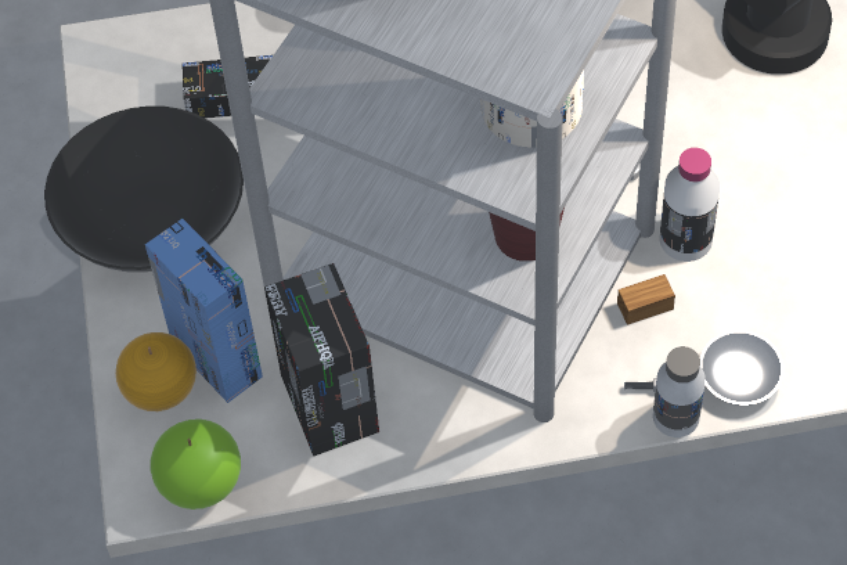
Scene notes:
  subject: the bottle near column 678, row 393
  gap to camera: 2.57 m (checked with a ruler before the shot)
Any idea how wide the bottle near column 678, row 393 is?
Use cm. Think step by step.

Depth = 257.0 cm (given)
Edge pixels: (656, 388), (701, 395)
Apparent size = √((701 - 656)² + (395 - 388)²) = 46 px
Focal length ≈ 2100 px
Actual size = depth · apparent size / focal length = 257.0 · 46 / 2100 = 5.6 cm
